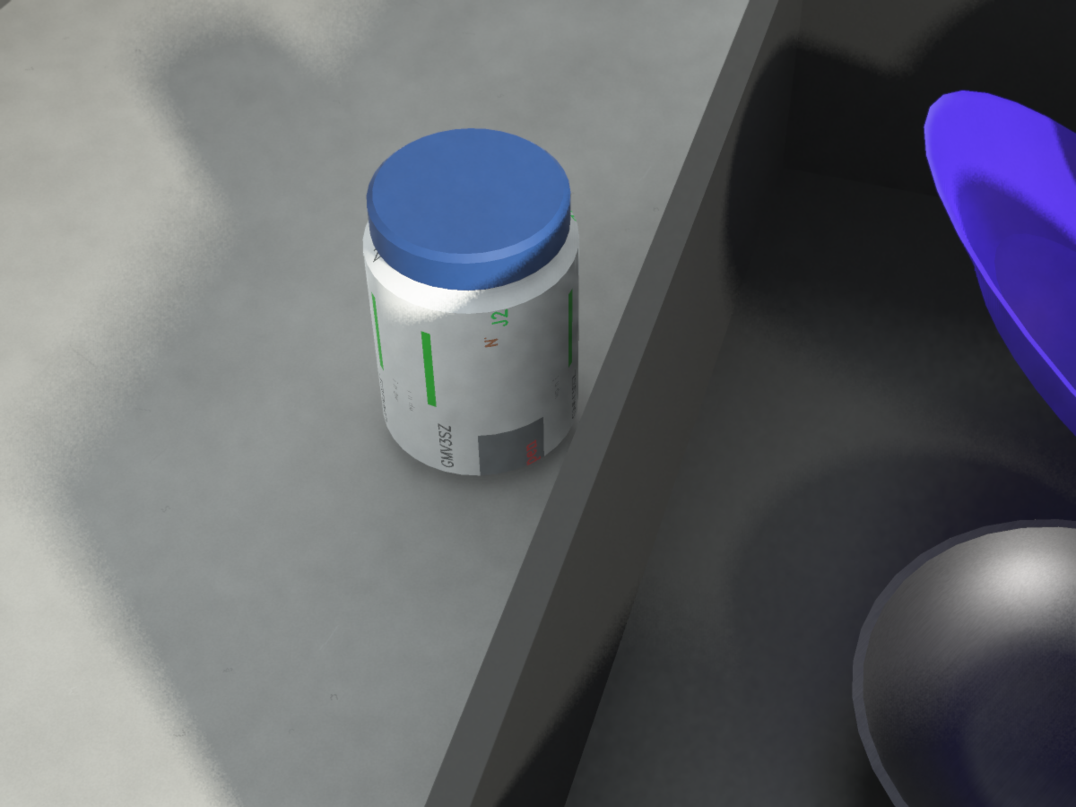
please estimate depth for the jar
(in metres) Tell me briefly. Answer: Approximately 0.497 m.
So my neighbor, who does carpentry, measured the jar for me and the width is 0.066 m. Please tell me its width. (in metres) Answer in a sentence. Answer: The answer is 0.066 m.
